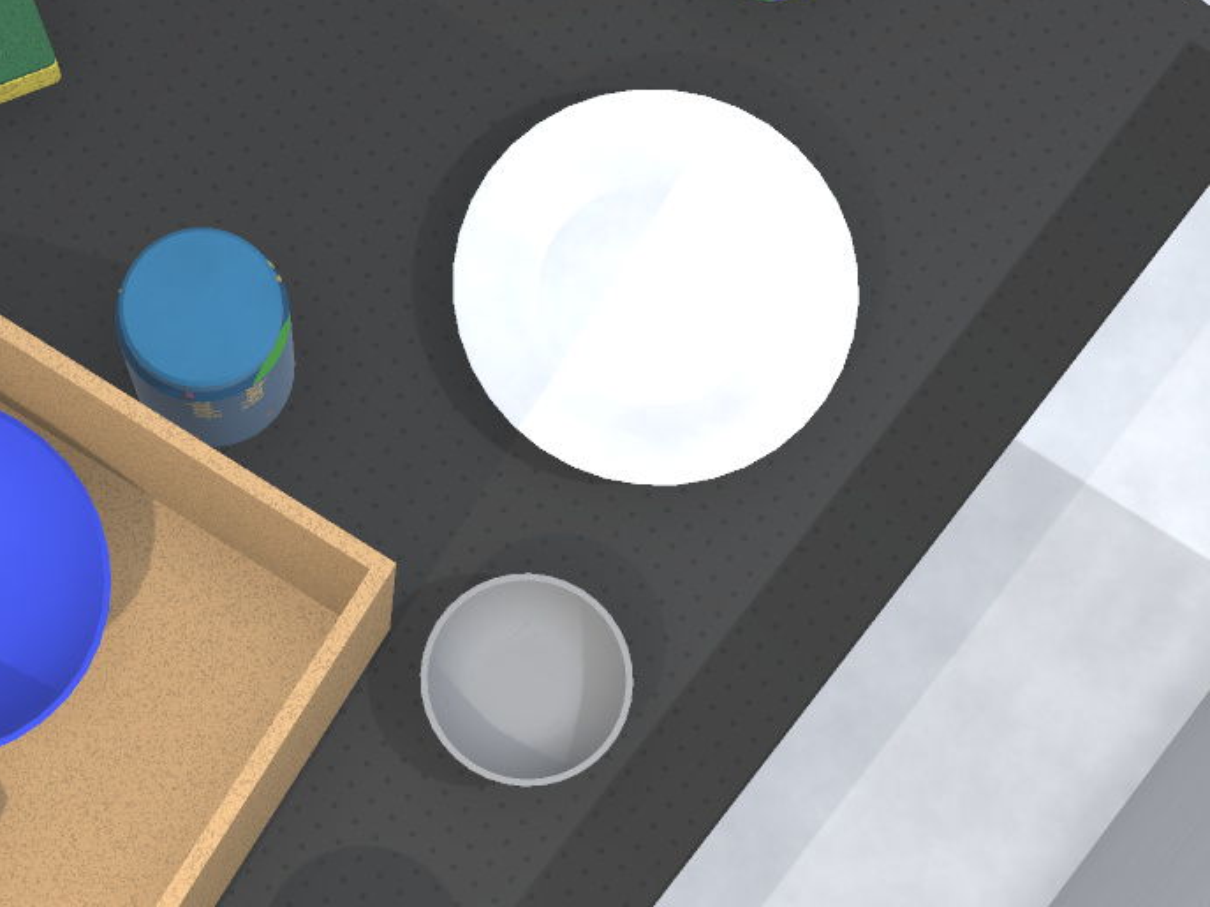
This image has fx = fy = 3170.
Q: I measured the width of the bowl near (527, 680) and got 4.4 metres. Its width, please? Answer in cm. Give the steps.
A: 4.4 metres can't be right, so I'll go by the picture.
Depth ≈ 140.4 cm
Opposite edges: (421, 679), (631, 679)
Span in the image = 631 - 421 = 210 px
Physical span = depth · span in the image / focal length = 140.4 · 210 / 3170 = 9.3 cm
